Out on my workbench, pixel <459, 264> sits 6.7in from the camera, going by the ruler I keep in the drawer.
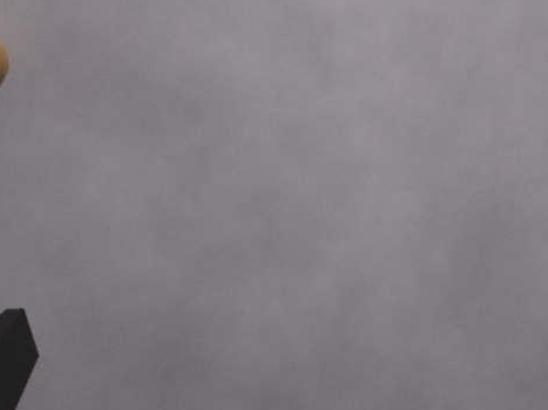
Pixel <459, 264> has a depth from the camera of 6.7in.
